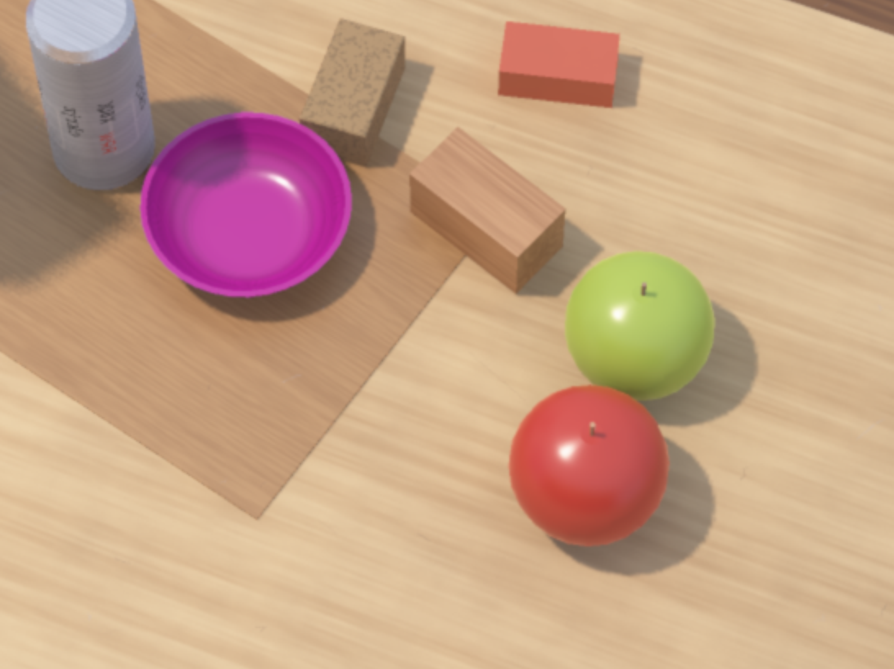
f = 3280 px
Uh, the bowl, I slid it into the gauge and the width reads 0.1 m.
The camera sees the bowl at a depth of 1.6 m.
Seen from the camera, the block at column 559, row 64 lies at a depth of 1.6 m.
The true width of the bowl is 0.1 m.
